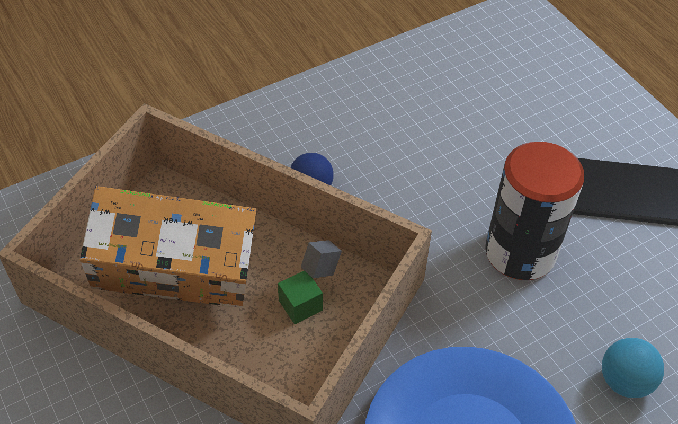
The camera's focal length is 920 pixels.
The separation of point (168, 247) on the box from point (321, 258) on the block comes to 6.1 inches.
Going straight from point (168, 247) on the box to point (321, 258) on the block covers 6.1 inches.
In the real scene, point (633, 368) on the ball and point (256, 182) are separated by 16.2 inches, point to point.
